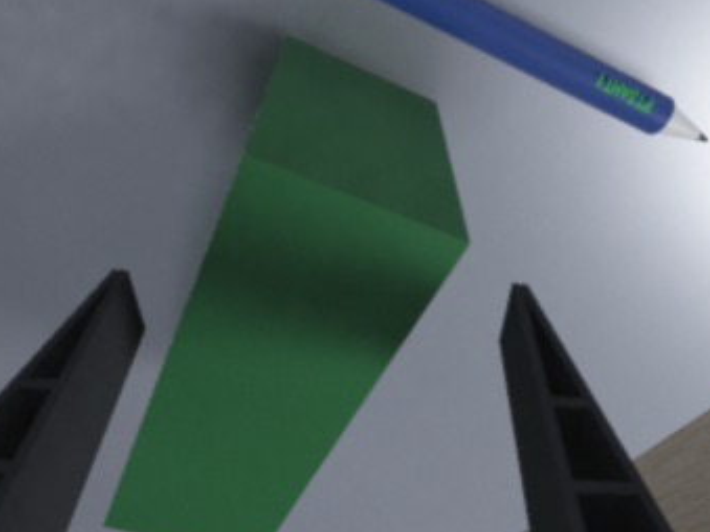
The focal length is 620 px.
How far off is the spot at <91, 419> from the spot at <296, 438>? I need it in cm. roughly 4 cm
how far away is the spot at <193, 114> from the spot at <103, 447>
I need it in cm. roughly 13.6 cm
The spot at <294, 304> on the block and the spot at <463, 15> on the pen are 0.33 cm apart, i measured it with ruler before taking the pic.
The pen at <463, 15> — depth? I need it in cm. roughly 12.3 cm
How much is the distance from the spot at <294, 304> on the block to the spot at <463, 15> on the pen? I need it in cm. It looks closer to 6.8 cm, so I'd double-check that 0.33 cm.
